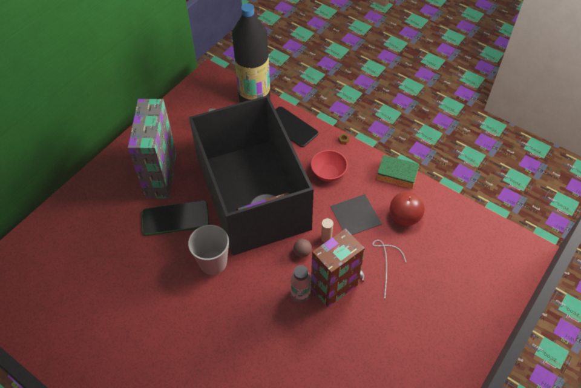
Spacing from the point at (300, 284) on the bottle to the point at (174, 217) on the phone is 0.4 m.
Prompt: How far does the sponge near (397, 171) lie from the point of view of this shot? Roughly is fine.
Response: 1.7 m.

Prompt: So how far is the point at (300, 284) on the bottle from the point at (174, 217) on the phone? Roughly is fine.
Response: That's given as 0.4 m.

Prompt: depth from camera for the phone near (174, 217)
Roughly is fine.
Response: Depth: 1.6 m.

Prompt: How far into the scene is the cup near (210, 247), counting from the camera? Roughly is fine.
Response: That's 1.6 m.

